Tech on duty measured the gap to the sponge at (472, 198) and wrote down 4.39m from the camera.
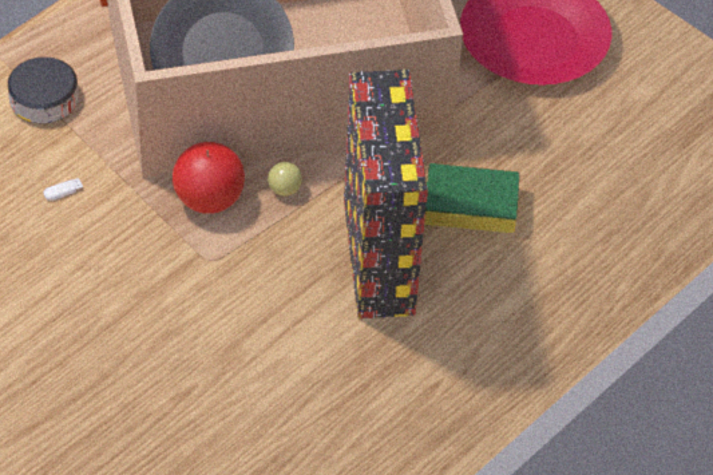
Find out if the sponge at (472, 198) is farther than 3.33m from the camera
Yes.

